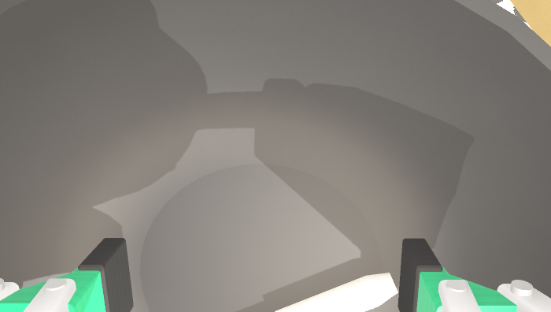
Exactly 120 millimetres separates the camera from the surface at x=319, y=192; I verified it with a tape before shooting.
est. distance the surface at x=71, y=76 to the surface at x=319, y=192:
65 millimetres
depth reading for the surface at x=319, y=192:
120 millimetres
